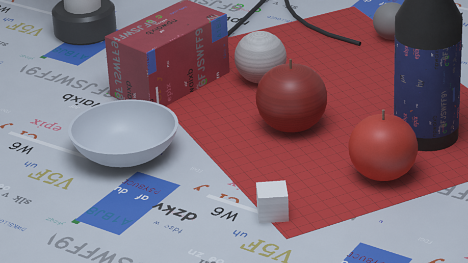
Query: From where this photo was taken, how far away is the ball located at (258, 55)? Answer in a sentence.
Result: The scene depth at the ball located at (258, 55) is 146 cm.
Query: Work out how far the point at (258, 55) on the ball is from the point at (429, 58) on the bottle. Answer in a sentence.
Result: Between the point at (258, 55) on the ball and the point at (429, 58) on the bottle, the distance is 22 cm.
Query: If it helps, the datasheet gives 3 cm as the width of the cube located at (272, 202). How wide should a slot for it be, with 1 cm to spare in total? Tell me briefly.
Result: Going by the figure you gave, it's 4 cm.
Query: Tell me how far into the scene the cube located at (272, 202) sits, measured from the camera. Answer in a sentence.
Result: The range from the camera to the cube located at (272, 202) is 135 cm.
